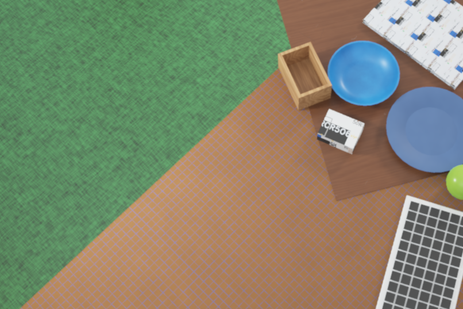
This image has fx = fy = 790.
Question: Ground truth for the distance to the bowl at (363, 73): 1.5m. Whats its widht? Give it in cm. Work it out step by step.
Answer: Depth ≈ 150.0 cm (from the question)
Edge pixels: (328, 73), (399, 73)
Apparent size = 399 − 328 = 71 px
Actual size = depth × apparent size ÷ focal length = 150.0 × 71 ÷ 790 = 13.5 cm
